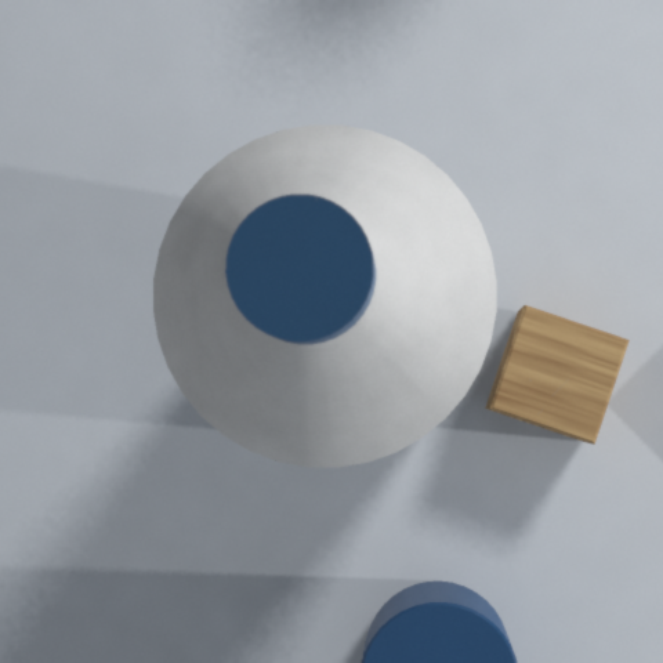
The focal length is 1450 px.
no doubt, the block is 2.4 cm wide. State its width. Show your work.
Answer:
True span: about 2.4 cm (your figure)
No estimate is needed, so the answer is 2.4 cm.
